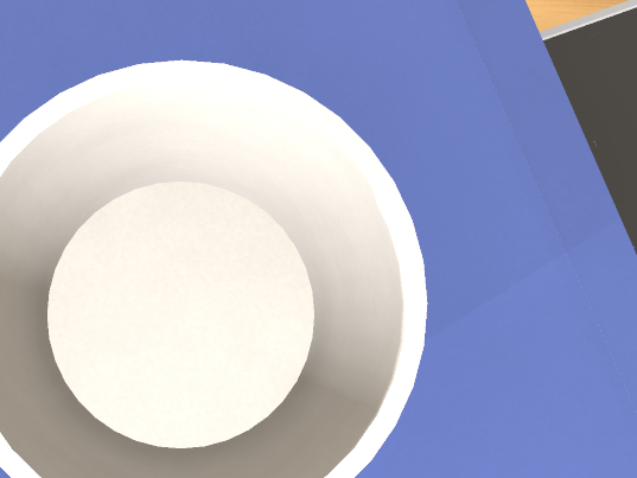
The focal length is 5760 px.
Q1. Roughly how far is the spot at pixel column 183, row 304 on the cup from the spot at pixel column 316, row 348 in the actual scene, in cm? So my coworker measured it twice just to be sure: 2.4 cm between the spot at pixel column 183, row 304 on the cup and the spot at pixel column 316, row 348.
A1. 2.4

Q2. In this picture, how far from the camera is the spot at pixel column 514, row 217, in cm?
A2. 94.3

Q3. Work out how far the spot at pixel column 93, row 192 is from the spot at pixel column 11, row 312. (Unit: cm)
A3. 3.4

